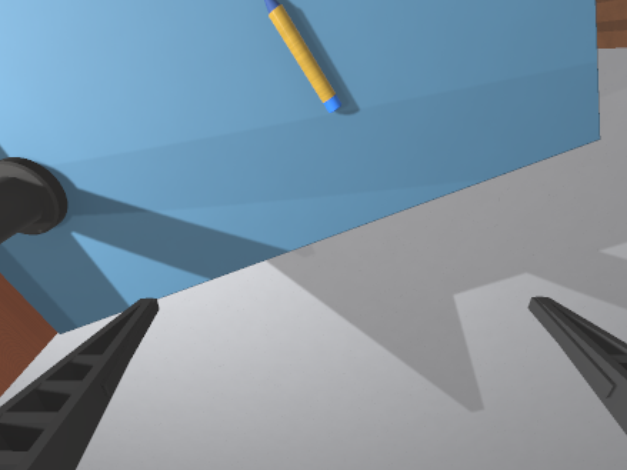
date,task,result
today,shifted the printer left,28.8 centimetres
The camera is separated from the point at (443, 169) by 40.5 centimetres.
